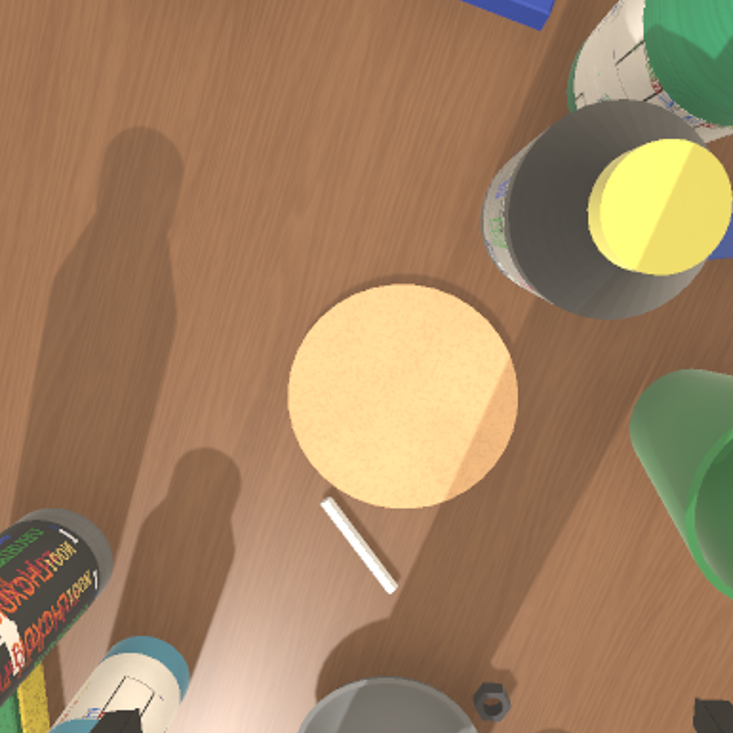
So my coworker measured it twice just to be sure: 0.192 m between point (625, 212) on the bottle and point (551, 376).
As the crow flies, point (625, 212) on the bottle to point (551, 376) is 0.192 m.
